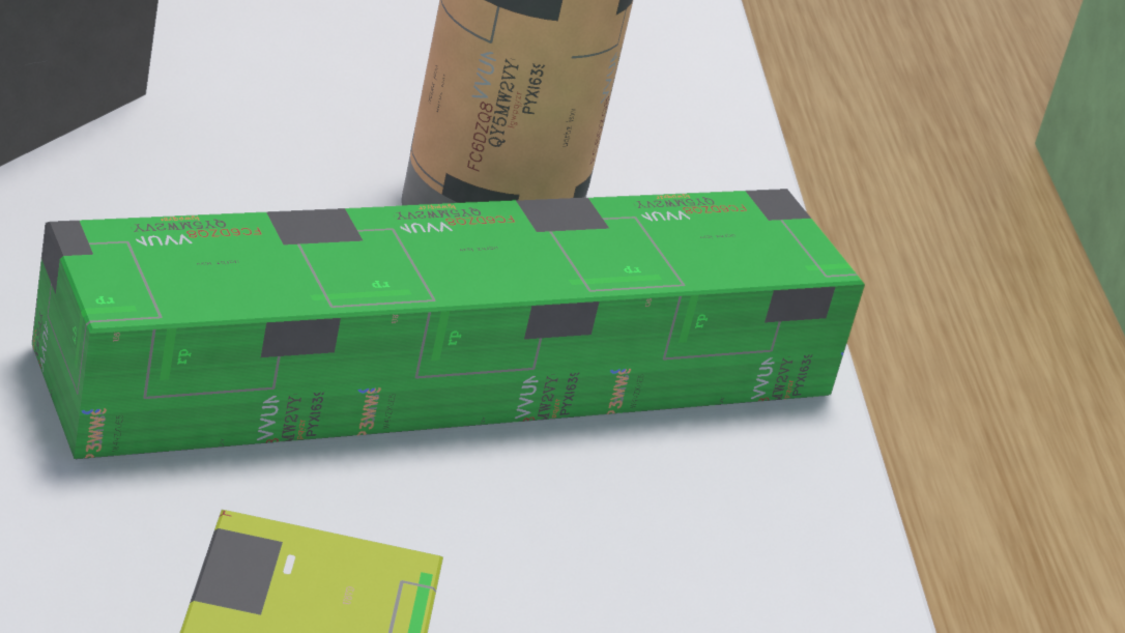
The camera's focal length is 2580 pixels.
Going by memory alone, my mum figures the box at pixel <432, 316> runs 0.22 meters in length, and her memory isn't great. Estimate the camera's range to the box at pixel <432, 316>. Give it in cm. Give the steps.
Real size ~ 20.6 cm
Edge pixels: (32, 341), (858, 304)
Size in pixels = sqrt((858 - 32)**2 + (341 - 304)**2) = 827 px
Depth = focal length * real size / size in pixels = 2580 * 20.6 / 827 = 64.3 cm
